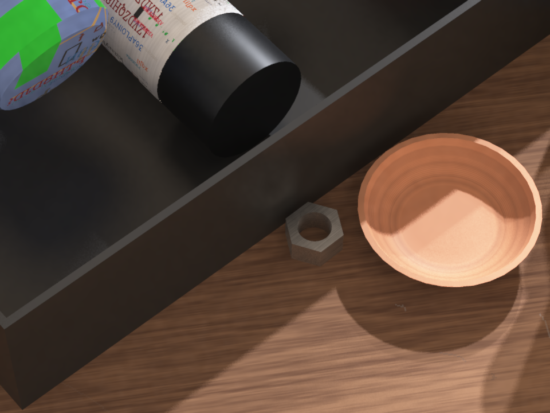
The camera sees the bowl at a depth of 37 inches.
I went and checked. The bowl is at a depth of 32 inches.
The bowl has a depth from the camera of 32 inches.
